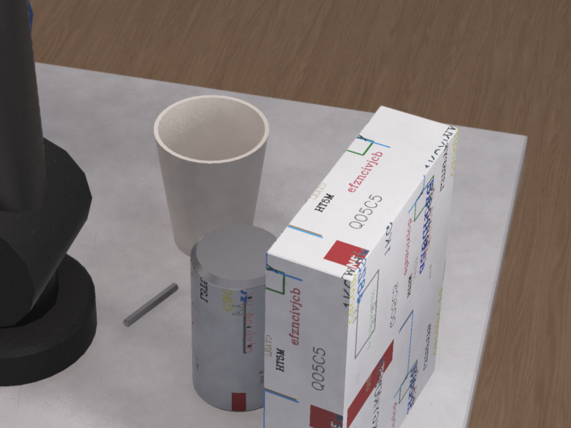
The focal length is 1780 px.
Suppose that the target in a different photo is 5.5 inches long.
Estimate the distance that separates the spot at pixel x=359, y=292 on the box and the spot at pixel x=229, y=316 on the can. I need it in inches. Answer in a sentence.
The segment joining the spot at pixel x=359, y=292 on the box and the spot at pixel x=229, y=316 on the can has a length of 6.2 inches.

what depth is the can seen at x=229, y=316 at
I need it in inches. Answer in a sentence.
The camera is separated from the can seen at x=229, y=316 by 46.6 inches.

